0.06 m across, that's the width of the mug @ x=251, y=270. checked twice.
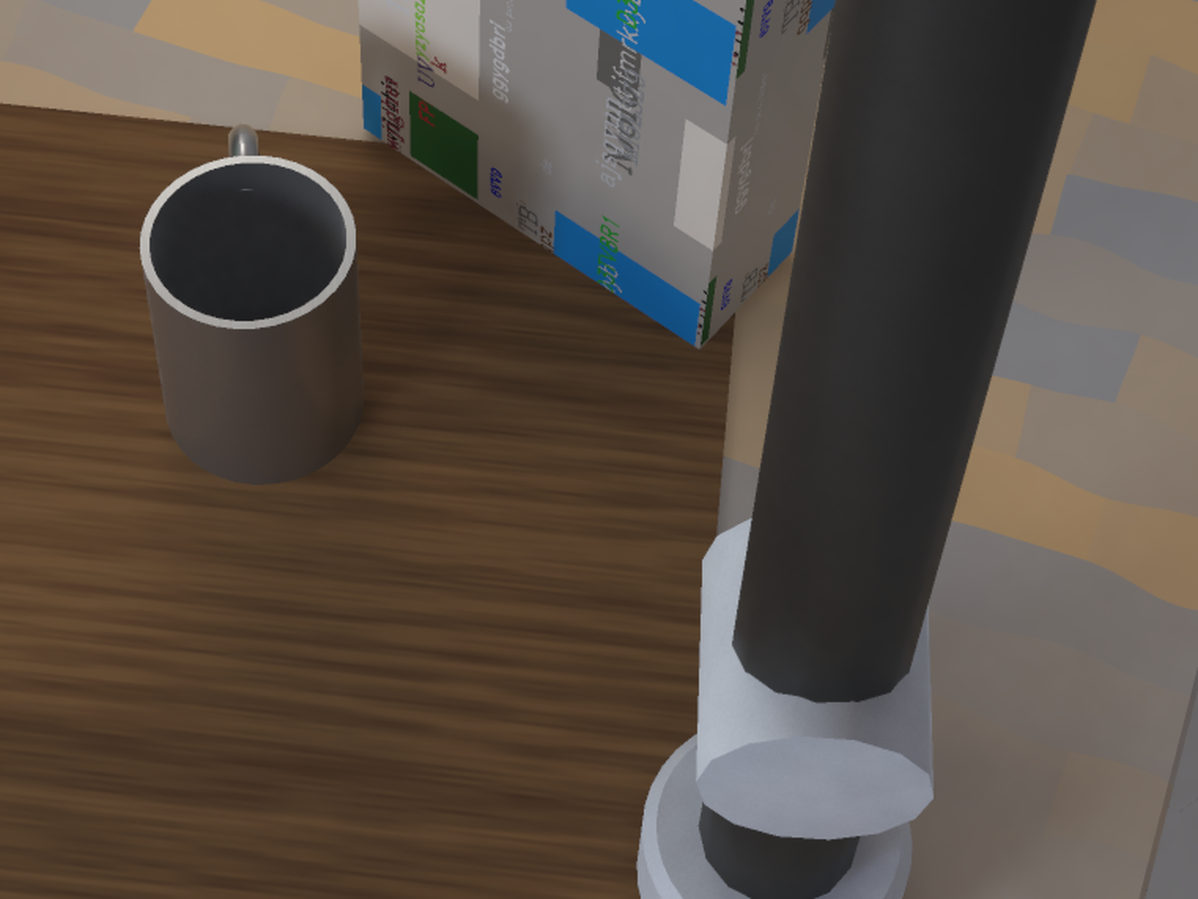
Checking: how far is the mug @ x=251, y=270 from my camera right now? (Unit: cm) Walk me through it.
Real size = 6.0 cm, as given
Edges: (152, 320), (357, 288)
Size in pixels = sqrt((357 - 152)^2 + (320 - 288)^2) = 207 px
Focal length: about 2680 px
Distance = focal length * real size / size in pixels = 2680 * 6.0 / 207 = 77.7 cm
